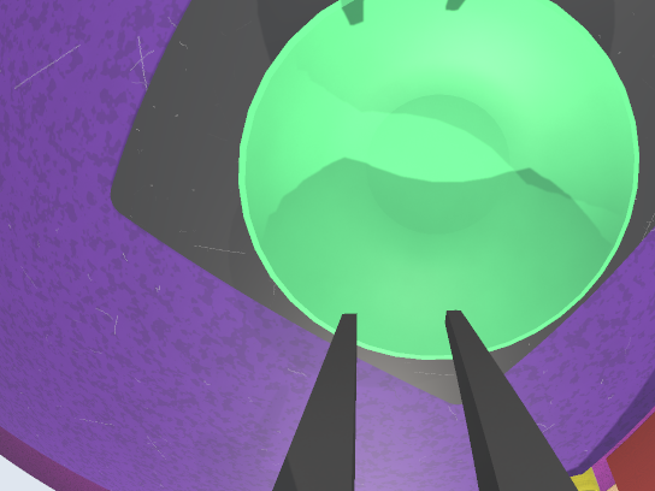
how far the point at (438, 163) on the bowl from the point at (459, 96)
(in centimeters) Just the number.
3.6
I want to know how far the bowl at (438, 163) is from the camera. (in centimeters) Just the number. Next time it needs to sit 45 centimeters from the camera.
18.6
